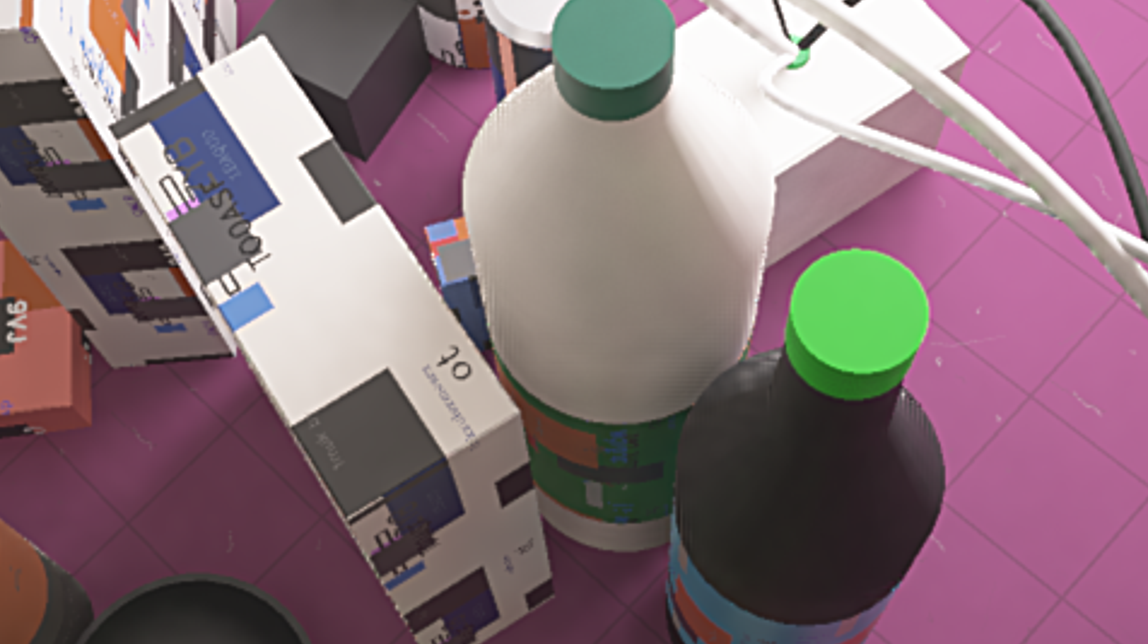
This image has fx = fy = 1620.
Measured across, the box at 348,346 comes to 5.6 centimetres.
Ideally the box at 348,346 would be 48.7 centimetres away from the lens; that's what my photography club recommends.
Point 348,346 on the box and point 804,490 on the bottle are 13.3 centimetres apart.
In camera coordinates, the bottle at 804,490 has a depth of 42.5 centimetres.
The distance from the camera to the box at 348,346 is 46.7 centimetres.
